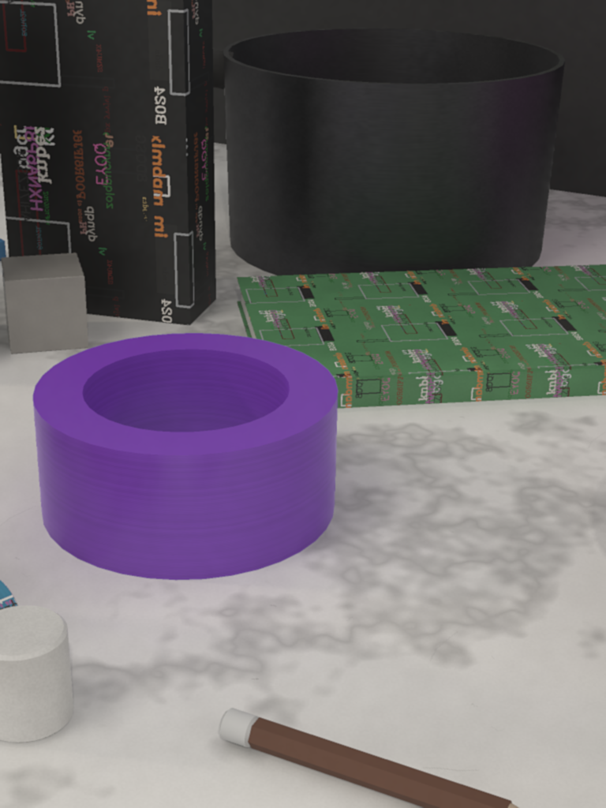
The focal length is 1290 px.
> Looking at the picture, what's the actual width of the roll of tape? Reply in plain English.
Edge to edge, the roll of tape spans 0.107m.
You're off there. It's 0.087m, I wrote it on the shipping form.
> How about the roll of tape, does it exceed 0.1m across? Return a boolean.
false
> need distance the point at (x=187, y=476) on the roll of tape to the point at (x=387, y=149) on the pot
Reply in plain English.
Measured point to point, the point at (x=187, y=476) on the roll of tape and the point at (x=387, y=149) on the pot are 0.254m apart.
